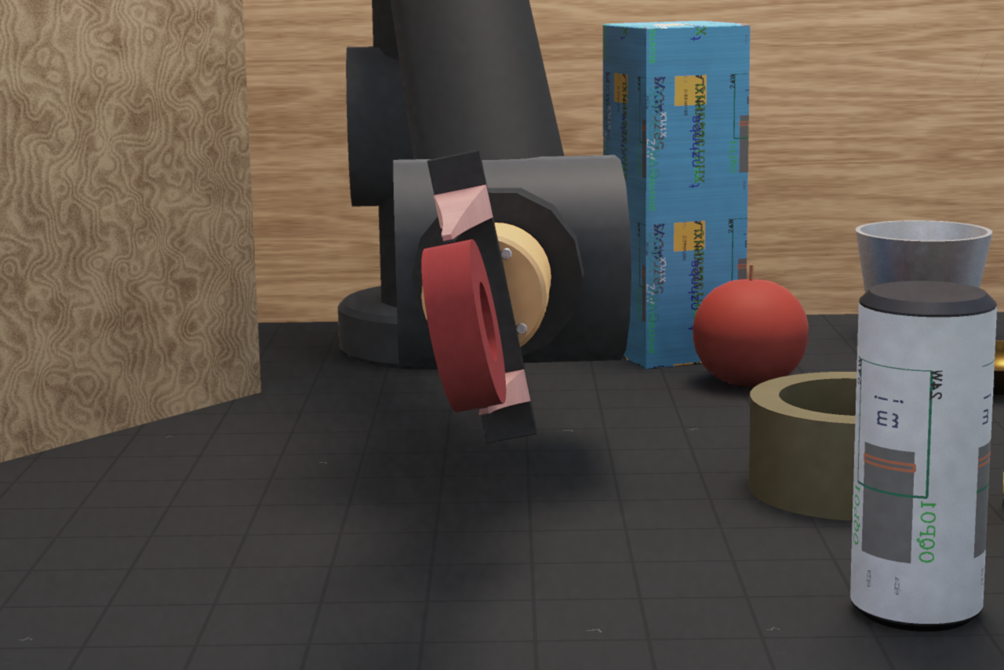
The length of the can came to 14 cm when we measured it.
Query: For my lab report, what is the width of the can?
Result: 5.2 cm
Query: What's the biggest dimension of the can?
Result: 14 cm
